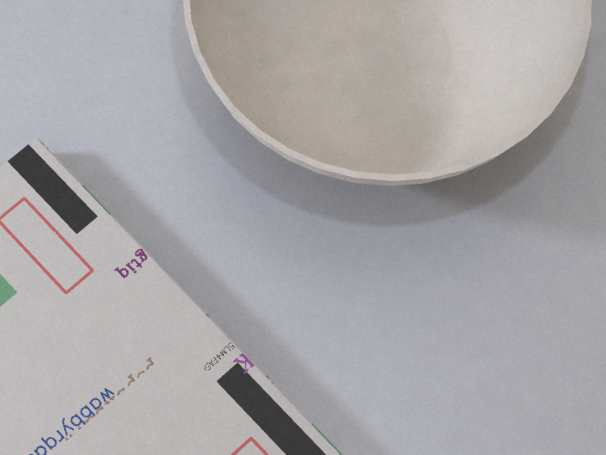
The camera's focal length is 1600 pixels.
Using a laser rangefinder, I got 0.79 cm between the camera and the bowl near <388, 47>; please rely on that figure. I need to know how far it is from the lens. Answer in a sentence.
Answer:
I think there's been a mix-up: it looks like 0.788 m, not 0.79 cm.
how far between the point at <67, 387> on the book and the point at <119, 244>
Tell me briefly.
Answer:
About 0.071 m apart.
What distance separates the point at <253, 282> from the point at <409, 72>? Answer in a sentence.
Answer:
The distance is about 0.131 m.
